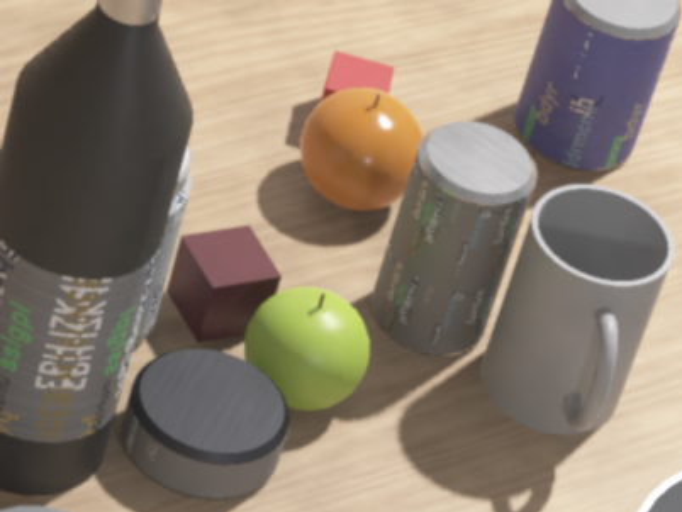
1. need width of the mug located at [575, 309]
~0.08 m.
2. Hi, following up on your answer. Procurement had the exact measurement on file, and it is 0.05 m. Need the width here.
0.05 m.
